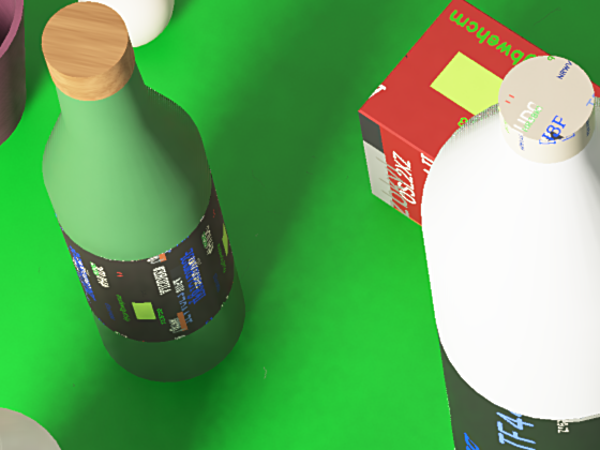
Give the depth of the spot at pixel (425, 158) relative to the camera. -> 133 centimeters.
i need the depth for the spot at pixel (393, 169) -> 136.5 centimeters.
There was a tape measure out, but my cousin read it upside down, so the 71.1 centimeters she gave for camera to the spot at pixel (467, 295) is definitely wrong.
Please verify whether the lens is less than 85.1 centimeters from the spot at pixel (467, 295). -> No.
